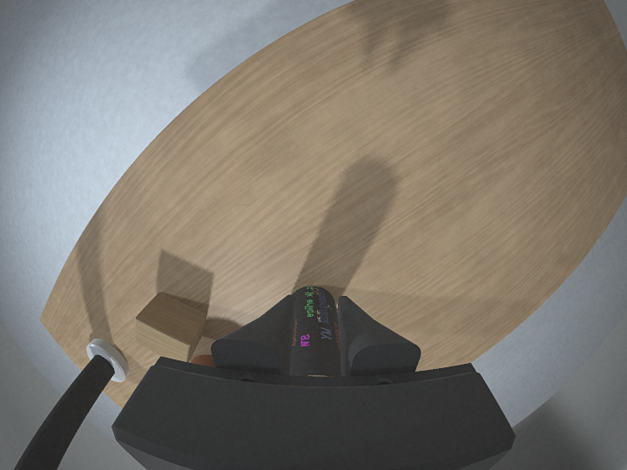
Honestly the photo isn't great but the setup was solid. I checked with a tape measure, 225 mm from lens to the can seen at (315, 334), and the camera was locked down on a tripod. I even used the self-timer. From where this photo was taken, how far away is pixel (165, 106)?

It's 1211 mm away.

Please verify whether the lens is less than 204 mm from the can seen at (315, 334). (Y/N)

N

